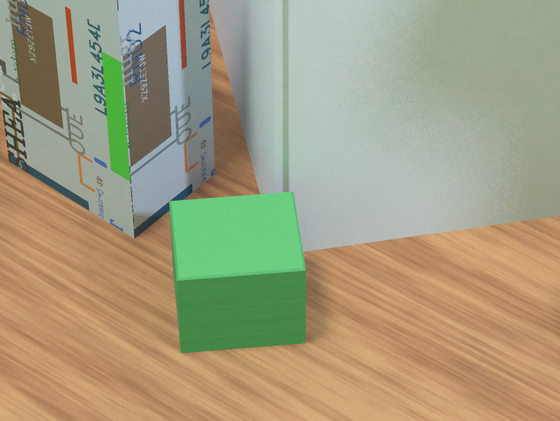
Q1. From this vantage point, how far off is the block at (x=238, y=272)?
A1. 0.953 metres

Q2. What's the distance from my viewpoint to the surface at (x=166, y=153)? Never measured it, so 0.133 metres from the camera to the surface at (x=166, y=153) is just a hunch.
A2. 1.027 metres

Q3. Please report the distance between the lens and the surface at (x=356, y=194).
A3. 1.013 metres

